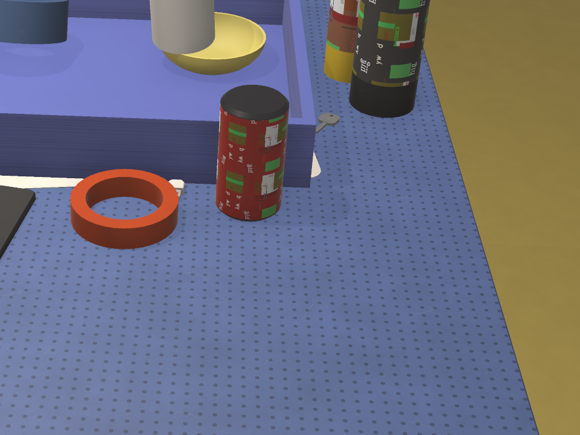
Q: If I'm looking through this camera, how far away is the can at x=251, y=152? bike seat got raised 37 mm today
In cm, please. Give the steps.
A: Real span ~ 6.4 cm
Opposite edges: (218, 150), (284, 155)
Apparent span = sqrt((284 - 218)**2 + (155 - 150)**2) = 66 px
Focal length ~ 1200 px
Distance = focal length * real span / apparent span = 1200 * 6.4 / 66 = 116.4 cm
